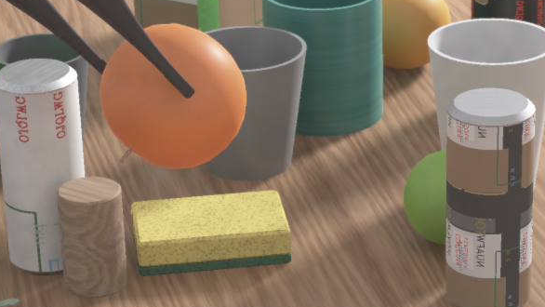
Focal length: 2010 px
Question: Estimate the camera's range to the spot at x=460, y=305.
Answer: ~124 cm

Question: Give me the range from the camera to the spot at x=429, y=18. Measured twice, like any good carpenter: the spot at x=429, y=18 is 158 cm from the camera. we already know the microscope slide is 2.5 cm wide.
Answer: 158 cm

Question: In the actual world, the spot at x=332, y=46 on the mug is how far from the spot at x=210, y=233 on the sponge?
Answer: ~23 cm

